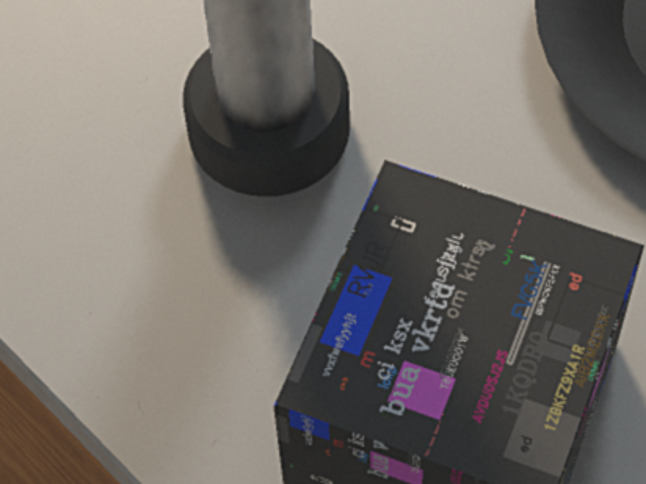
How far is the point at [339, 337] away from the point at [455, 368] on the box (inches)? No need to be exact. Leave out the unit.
2
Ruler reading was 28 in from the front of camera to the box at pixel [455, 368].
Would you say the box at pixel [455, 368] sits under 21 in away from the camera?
No
